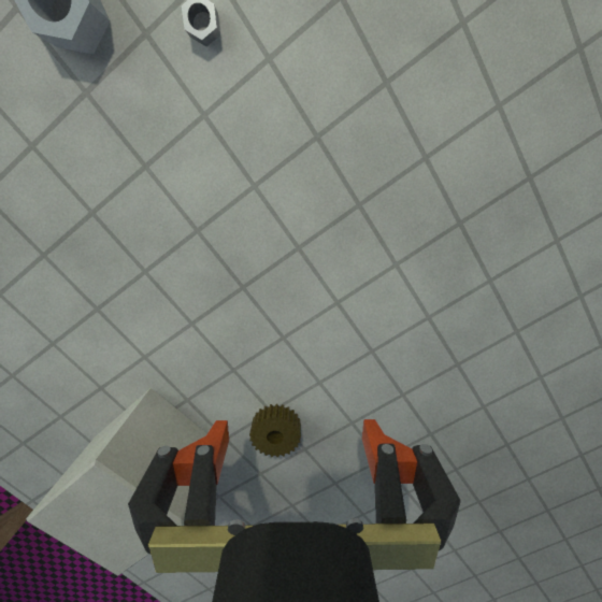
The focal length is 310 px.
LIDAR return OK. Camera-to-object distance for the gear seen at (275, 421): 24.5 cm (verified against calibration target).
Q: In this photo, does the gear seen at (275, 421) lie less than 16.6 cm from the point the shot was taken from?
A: no
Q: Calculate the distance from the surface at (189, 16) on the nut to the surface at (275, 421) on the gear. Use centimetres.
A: 26.4
